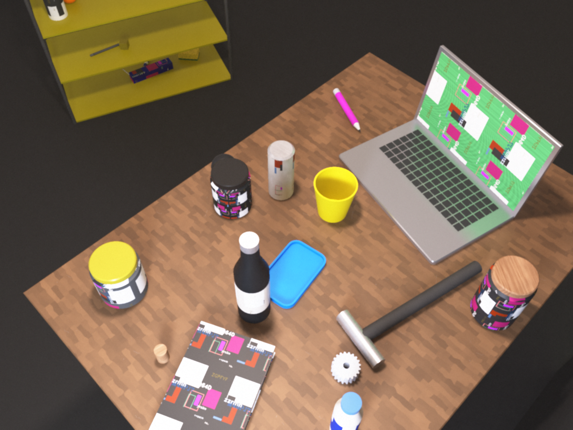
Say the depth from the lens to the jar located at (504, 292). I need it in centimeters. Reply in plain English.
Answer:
The jar located at (504, 292) has a depth from the camera of 94.3 cm.
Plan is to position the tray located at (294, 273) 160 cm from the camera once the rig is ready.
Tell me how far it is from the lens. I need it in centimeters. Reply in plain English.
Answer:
Relative to the camera, the tray located at (294, 273) sits at a depth of 110.3 cm.
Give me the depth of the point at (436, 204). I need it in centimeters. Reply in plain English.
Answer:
The range from the camera to the point at (436, 204) is 119.3 cm.
